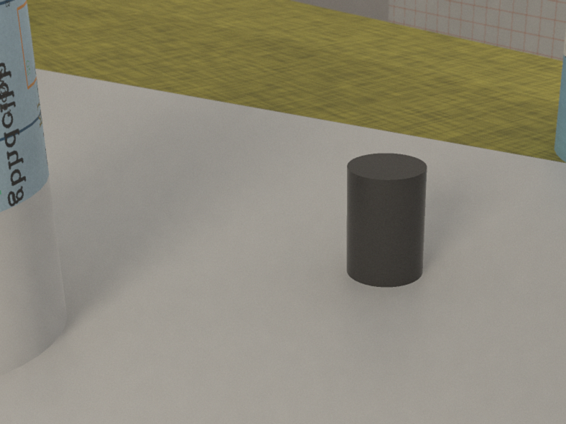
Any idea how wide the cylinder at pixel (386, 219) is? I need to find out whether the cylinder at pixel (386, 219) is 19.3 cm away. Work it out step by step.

Depth ≈ 25.8 cm
Endpoints: (347, 219), (424, 220)
Apparent span = √((424 - 347)² + (220 - 219)²) = 77 px
Focal length ≈ 940 px
Real span = depth × apparent span / focal length = 25.8 × 77 / 940 = 2.1 cm
